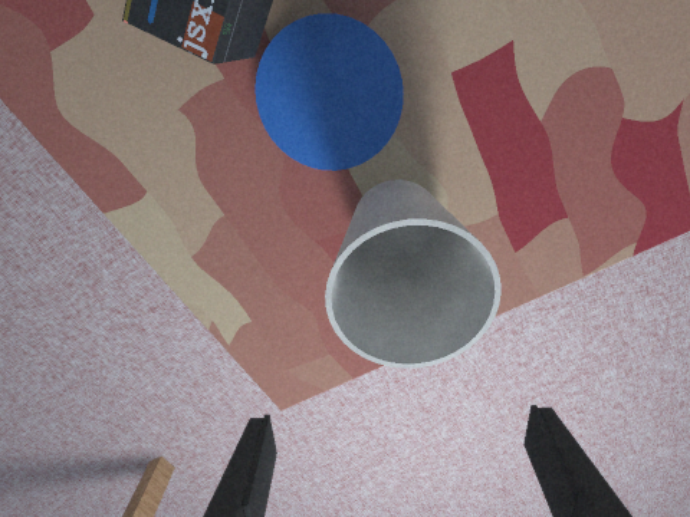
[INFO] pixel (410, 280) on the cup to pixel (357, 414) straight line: 1.14 m
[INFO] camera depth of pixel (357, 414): 1.32 m
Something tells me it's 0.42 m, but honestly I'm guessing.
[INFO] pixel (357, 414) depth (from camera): 1.32 m
